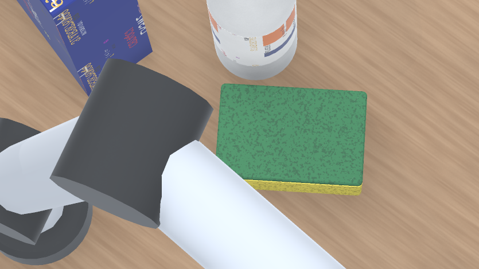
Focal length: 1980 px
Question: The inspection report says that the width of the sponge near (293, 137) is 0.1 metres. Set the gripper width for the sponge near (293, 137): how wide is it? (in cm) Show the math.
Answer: True size = 10.0 cm (from the question)
No estimate is needed, so the answer is 10.0 cm.
